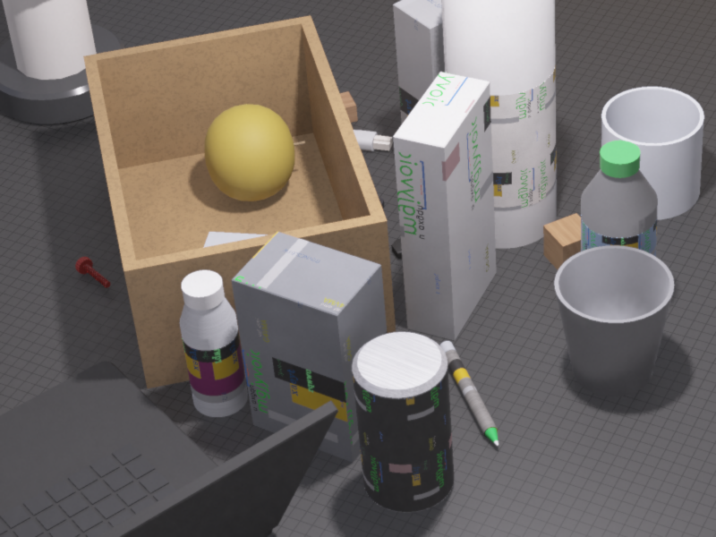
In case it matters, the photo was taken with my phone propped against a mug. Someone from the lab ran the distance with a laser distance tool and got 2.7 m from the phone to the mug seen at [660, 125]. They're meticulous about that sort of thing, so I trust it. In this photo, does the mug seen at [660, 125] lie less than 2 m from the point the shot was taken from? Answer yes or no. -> No.
